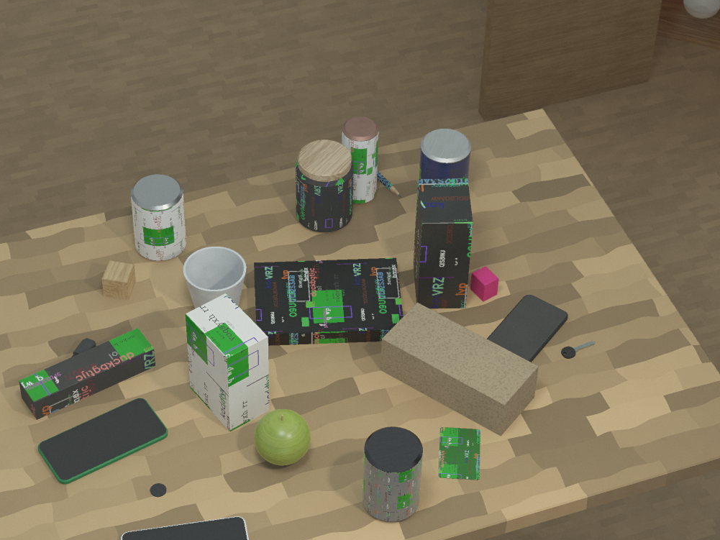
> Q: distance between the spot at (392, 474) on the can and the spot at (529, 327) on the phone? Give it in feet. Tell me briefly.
It's about 1.3 feet.
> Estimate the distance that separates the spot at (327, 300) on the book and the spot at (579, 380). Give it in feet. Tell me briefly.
Around 1.2 feet, point to point.
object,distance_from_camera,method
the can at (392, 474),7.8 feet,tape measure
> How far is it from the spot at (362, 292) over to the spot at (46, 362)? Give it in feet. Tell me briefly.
1.5 feet
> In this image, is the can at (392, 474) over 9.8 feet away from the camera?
no
